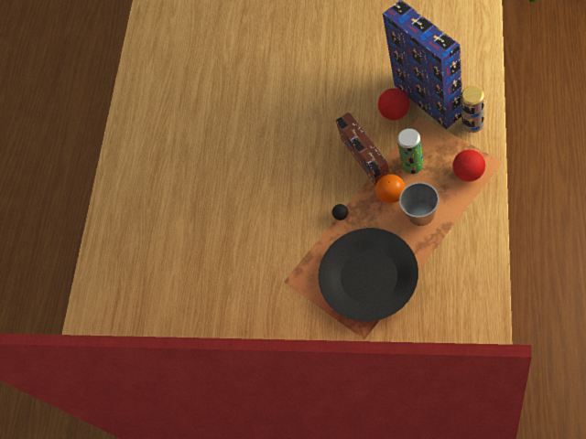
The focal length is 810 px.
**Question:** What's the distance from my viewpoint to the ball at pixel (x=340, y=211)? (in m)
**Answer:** The depth is 1.94 metres.

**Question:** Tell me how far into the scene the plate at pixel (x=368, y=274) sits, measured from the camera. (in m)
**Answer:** The depth is 1.89 metres.

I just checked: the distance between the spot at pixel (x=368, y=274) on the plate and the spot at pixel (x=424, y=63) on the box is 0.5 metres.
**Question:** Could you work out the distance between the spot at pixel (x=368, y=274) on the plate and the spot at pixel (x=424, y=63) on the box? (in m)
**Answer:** It's 0.5 metres, as stated.

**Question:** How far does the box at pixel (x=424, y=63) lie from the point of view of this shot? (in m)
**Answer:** 1.84 metres from the camera.

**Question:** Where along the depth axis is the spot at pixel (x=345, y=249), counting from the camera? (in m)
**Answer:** 1.91 metres.

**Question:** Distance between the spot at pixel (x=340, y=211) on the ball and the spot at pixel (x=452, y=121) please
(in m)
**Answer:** It comes to 0.37 metres.

